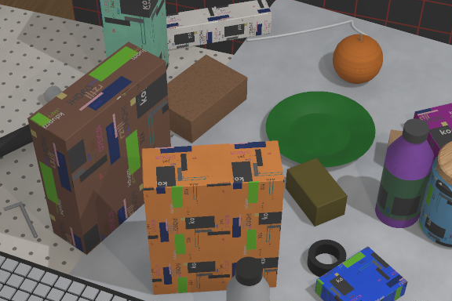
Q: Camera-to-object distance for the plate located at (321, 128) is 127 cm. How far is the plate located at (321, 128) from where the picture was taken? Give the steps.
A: Depth ~ 127.0 cm (from the question)
Answer: 127.0 cm
